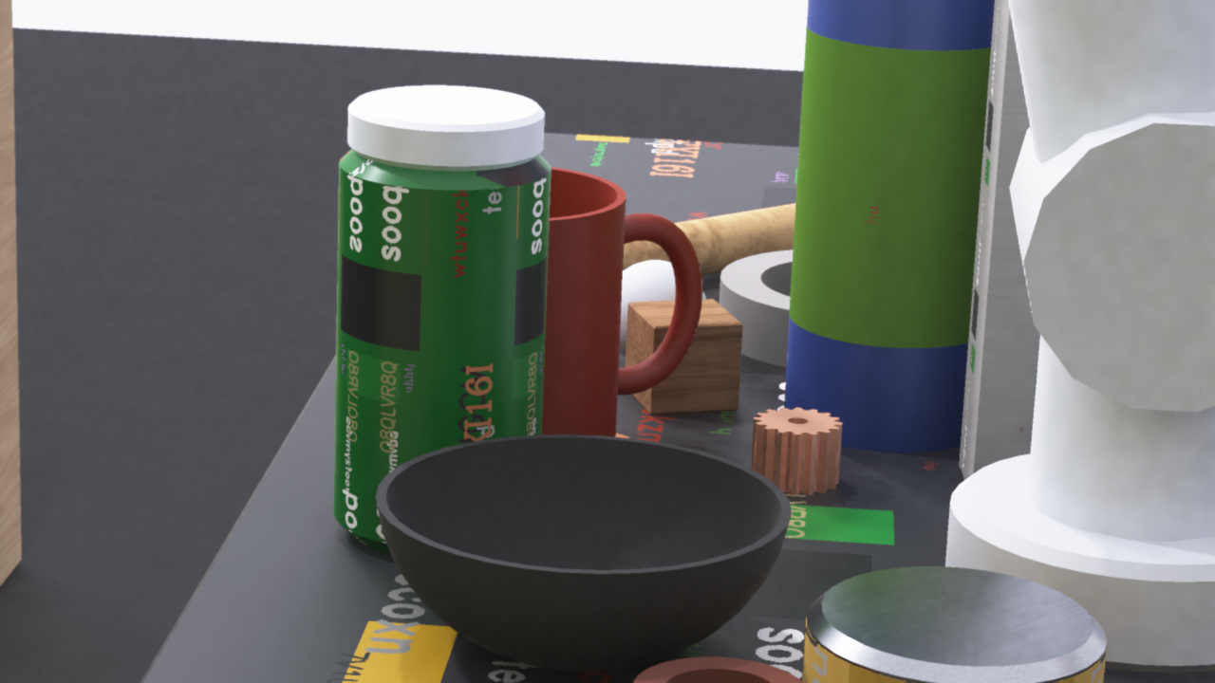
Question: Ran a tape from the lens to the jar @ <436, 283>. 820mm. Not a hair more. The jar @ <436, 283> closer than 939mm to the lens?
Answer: Yes.

